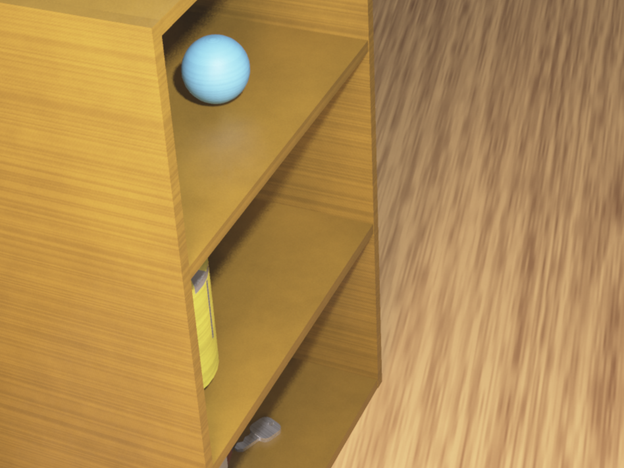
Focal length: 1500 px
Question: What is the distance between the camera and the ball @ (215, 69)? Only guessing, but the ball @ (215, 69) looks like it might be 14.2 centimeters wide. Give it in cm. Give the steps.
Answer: Physical size ≈ 3.9 cm
Edges: (191, 93), (239, 44)
Size in the image = √((239 - 191)² + (93 - 44)²) = 69 px
Depth = focal length × physical size / size in the image = 1500 × 3.9 / 69 = 84.8 cm
